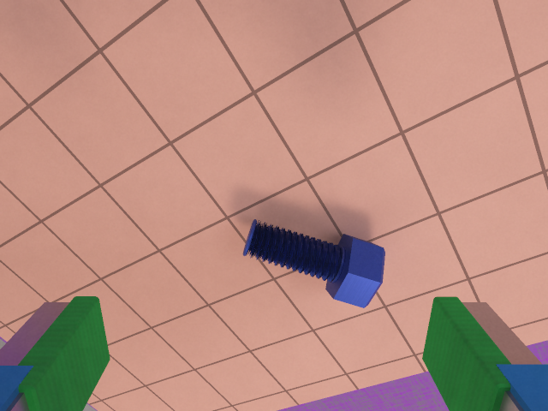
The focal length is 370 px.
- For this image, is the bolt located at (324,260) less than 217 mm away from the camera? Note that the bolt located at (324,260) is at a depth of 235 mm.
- no
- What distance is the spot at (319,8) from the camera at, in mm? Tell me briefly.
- Seen from the camera, the spot at (319,8) lies at a depth of 189 mm.
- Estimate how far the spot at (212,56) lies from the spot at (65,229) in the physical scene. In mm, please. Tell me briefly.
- The Euclidean distance from the spot at (65,229) to the spot at (212,56) measures 172 mm.
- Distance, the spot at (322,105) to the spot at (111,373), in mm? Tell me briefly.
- The distance from the spot at (322,105) to the spot at (111,373) is 328 mm.
